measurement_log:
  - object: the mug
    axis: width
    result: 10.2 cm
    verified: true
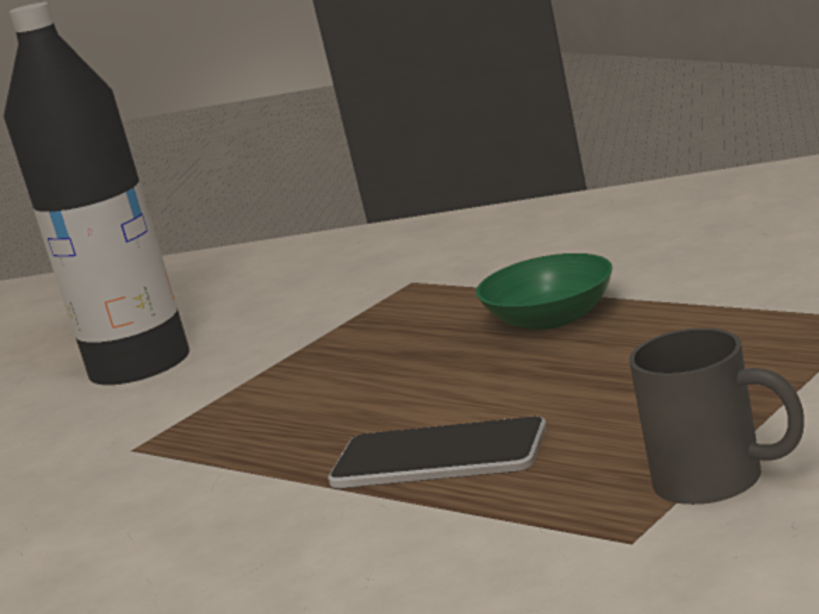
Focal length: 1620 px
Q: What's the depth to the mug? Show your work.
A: True span ≈ 10.2 cm, as given
Edge pixels: (641, 426), (798, 397)
Apparent span = sqrt((798 - 641)^2 + (426 - 397)^2) = 160 px
Distance = focal length * true span / apparent span = 1620 * 10.2 / 160 = 103.3 cm
